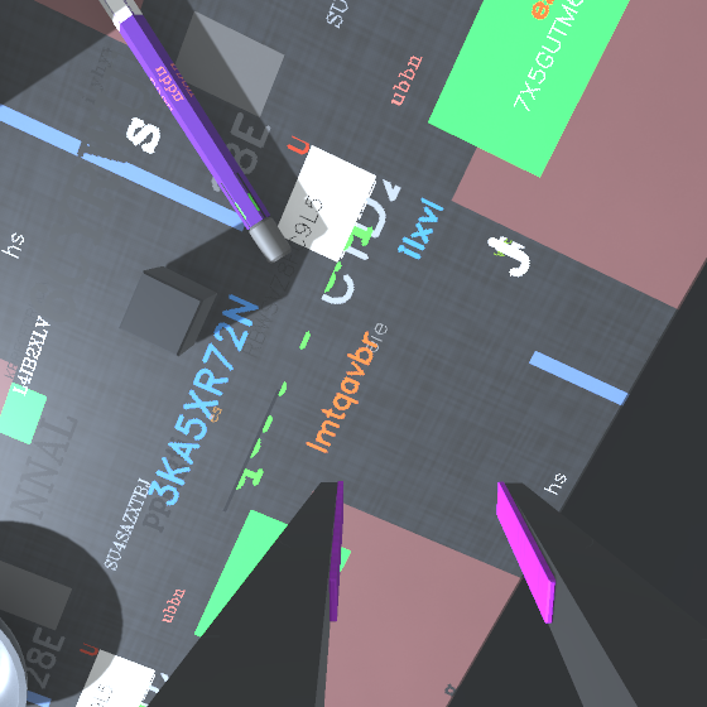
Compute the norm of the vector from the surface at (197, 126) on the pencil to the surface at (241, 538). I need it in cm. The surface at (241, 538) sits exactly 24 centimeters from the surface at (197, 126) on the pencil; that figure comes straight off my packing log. From what you told me, 24 centimeters.
